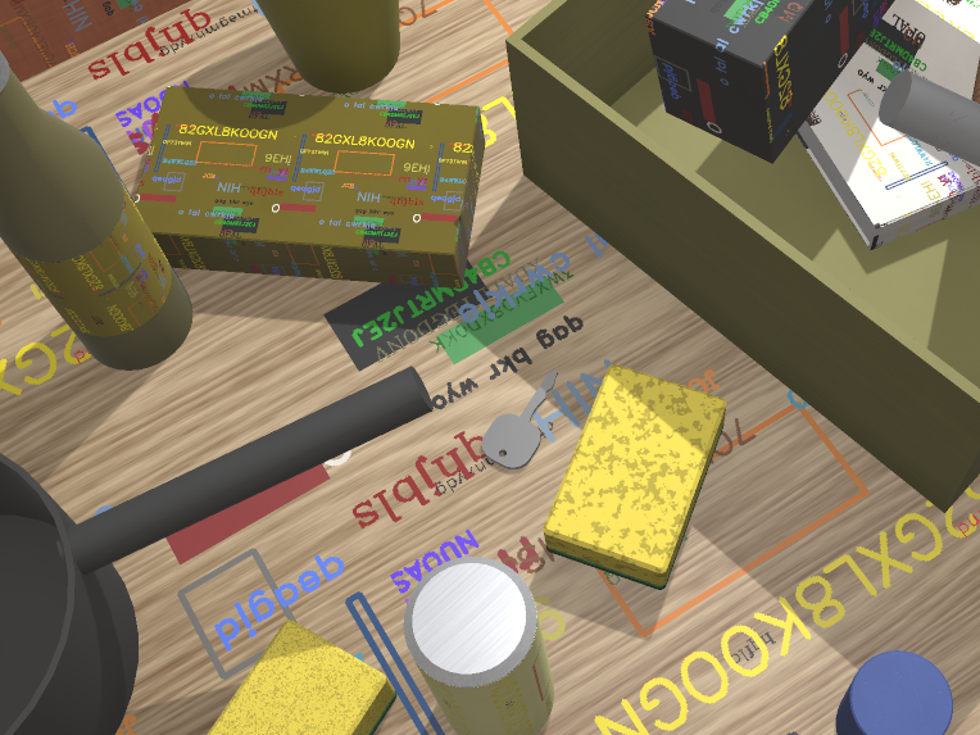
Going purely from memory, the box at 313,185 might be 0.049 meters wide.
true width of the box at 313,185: 0.102 meters.
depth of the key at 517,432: 0.744 meters.
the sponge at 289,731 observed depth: 0.646 meters.
